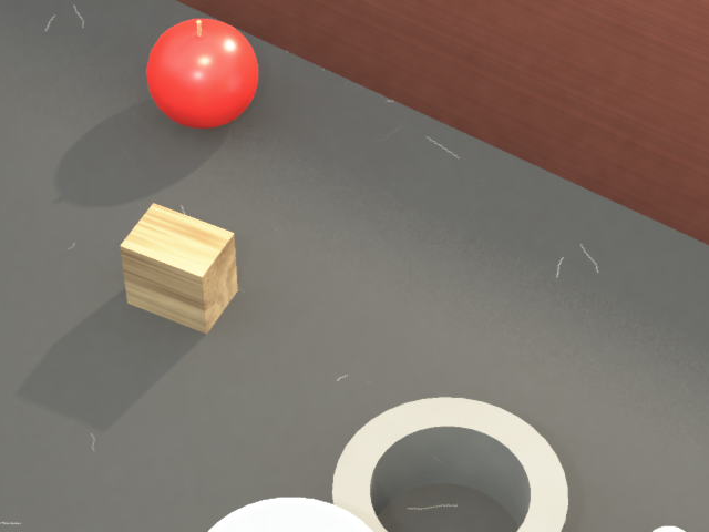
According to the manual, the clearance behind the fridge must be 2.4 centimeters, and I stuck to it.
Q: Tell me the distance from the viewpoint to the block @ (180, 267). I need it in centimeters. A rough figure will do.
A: approx. 98 centimeters
